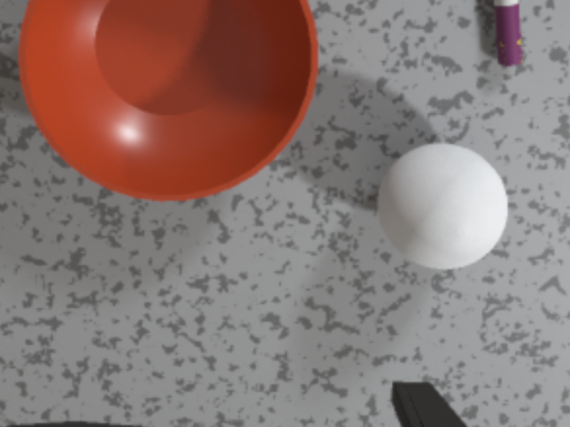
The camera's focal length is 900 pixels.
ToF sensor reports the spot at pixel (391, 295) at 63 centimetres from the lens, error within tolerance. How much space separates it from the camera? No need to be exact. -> 63 centimetres
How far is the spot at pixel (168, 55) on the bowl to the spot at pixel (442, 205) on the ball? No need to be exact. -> 18 centimetres
